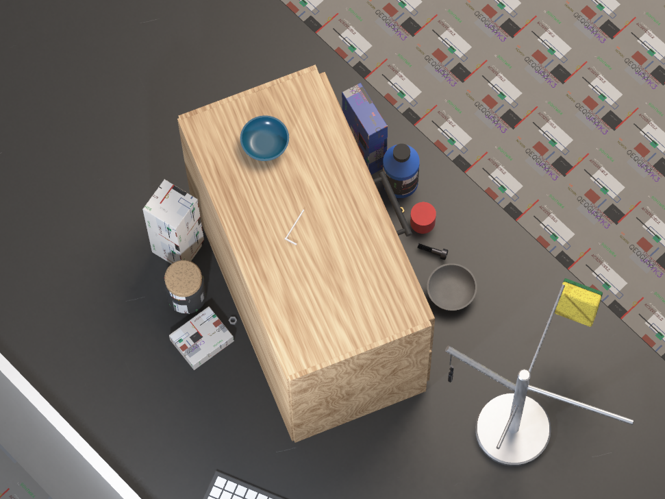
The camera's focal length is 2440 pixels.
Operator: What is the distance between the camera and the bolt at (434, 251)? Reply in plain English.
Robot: I'd estimate 427 centimeters.
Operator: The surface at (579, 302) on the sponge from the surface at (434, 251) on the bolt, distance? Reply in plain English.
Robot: Around 37 centimeters.
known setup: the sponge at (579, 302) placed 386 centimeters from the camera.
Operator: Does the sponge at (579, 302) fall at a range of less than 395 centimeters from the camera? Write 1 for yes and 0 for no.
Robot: 1
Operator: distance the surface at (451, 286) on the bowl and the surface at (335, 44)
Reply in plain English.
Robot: Straight line: 105 centimeters.
